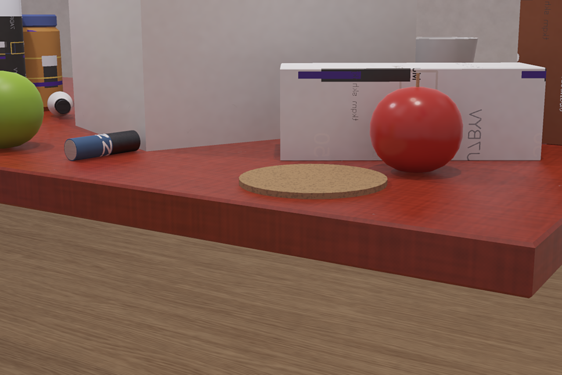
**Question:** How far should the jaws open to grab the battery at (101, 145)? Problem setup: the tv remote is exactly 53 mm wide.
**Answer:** ~18 mm

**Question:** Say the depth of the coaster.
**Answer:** ~544 mm

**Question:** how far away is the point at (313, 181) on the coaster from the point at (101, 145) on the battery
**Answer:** ~205 mm

